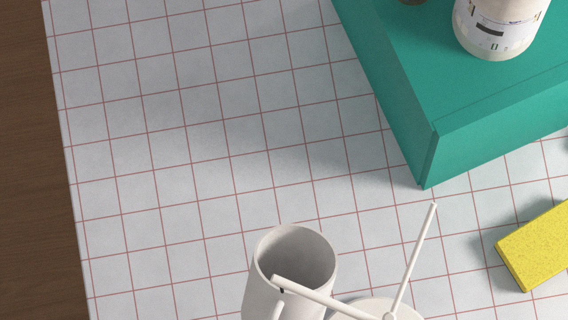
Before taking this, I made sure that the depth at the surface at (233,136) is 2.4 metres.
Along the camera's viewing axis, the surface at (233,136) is 2.4 metres out.
